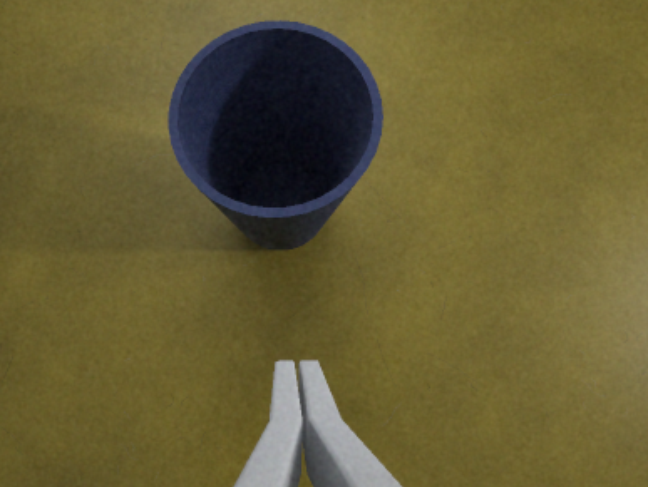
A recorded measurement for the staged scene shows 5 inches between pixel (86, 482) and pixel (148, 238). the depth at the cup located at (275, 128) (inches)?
10.1
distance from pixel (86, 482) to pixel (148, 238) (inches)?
5
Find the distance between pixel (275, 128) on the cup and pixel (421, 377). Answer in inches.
5.8
